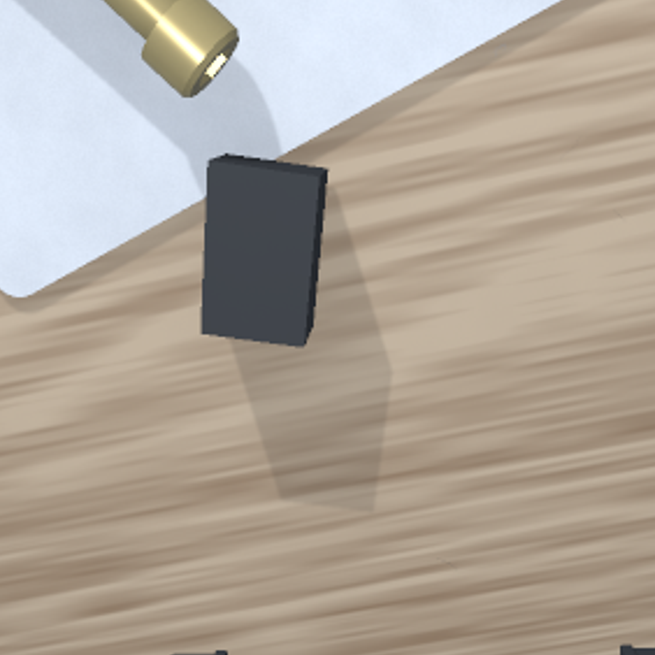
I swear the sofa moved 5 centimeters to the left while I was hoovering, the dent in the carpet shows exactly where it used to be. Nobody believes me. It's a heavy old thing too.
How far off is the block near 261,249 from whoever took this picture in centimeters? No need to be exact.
Depth: 26 centimeters.
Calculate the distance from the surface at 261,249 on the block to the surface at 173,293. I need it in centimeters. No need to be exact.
It's about 5 centimeters.
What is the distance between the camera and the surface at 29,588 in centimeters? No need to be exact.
The depth is 34 centimeters.
